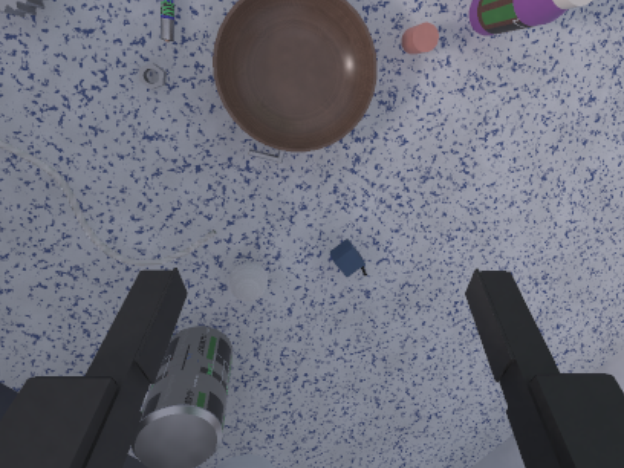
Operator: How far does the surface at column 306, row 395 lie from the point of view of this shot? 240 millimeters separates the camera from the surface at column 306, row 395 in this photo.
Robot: 240 millimeters
